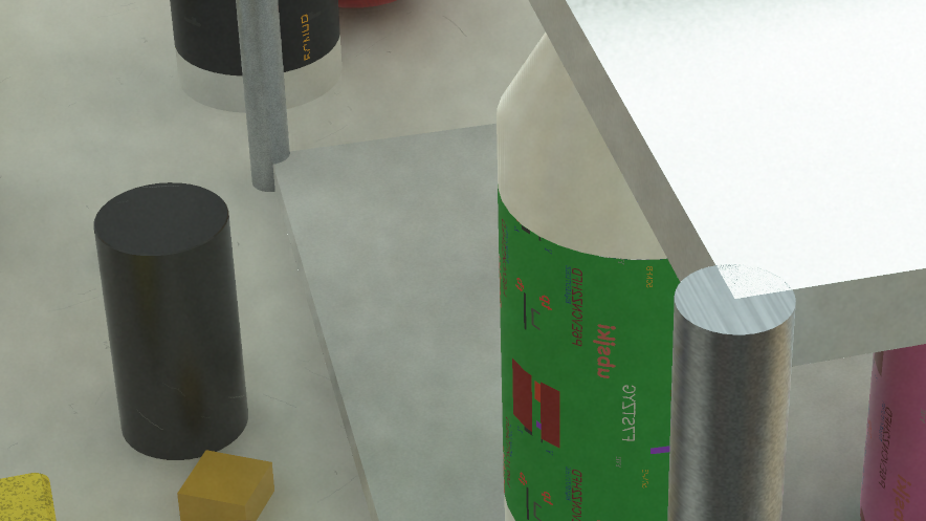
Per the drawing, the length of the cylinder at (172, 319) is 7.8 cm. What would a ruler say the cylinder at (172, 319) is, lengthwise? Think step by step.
Real size = 7.8 cm (as stated)
There's nothing to calculate: the length is 7.8 cm.
